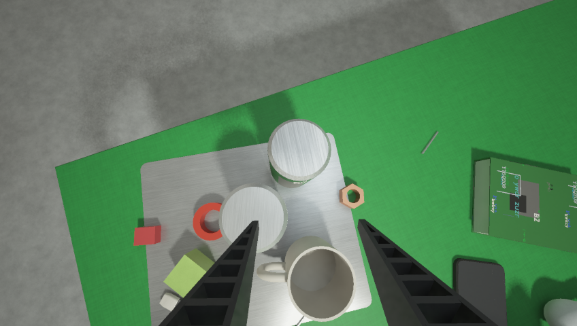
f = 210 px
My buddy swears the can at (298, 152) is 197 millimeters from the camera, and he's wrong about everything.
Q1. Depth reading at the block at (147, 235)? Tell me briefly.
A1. Depth: 290 millimeters.

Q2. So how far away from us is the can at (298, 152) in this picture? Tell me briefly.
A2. Looks like 214 millimeters.

